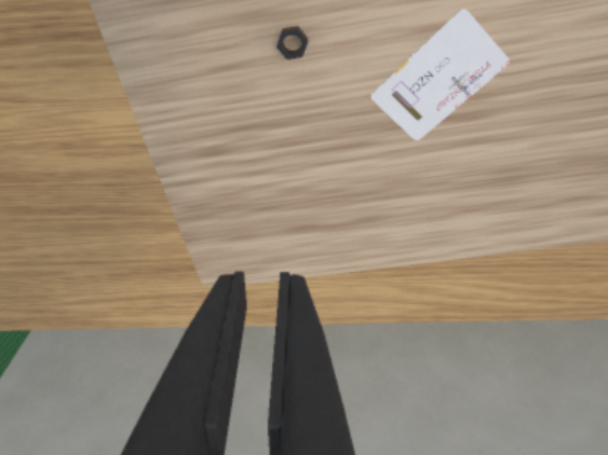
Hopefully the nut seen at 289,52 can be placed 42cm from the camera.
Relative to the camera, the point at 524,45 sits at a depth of 31.8cm.
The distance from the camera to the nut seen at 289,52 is 31.8cm.
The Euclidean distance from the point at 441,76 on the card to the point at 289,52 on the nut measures 11cm.
